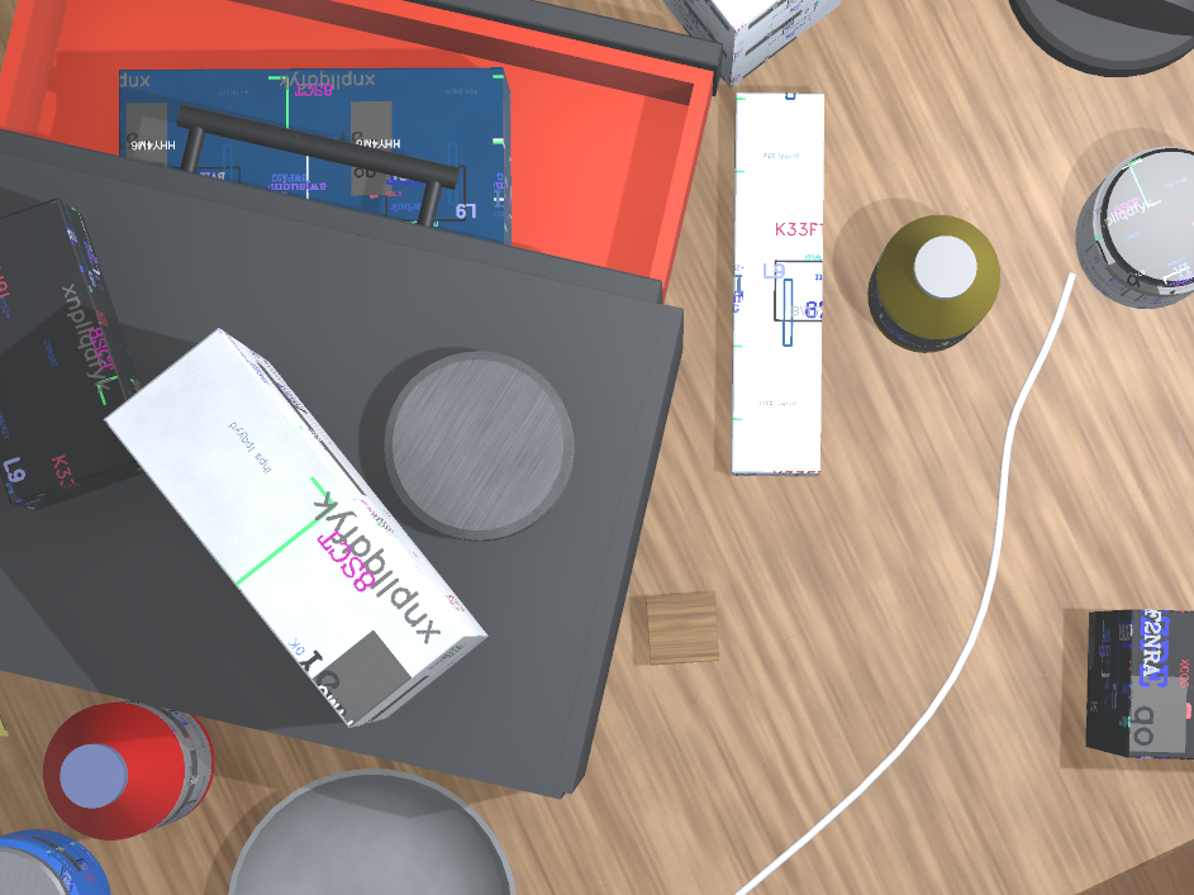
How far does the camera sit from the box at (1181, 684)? roughly 6 feet
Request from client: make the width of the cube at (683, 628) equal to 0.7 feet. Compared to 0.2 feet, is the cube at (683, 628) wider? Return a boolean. false
